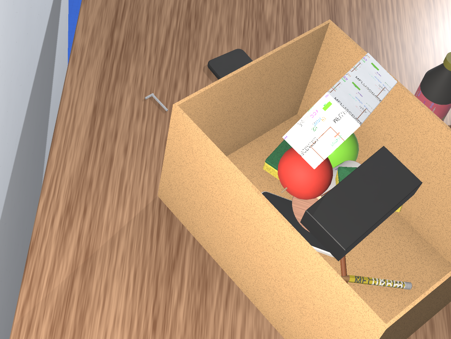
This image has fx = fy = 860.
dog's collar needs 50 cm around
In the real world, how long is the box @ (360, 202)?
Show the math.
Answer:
Depth ≈ 113.7 cm
Edge pixels: (317, 239), (403, 164)
Apparent size = √((403 - 317)² + (239 - 164)²) = 114 px
Actual size = depth · apparent size / focal length = 113.7 · 114 / 860 = 15.1 cm
